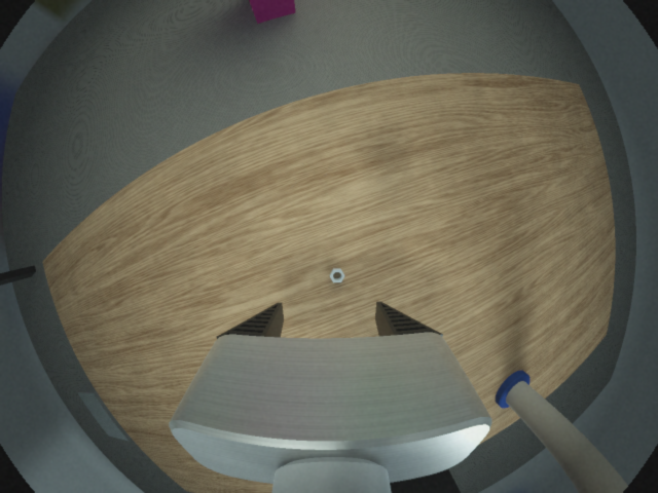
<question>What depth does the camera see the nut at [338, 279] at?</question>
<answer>29.1cm</answer>
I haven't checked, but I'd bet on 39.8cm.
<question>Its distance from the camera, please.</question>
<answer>29.1cm</answer>
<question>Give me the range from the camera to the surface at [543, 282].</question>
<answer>31.4cm</answer>
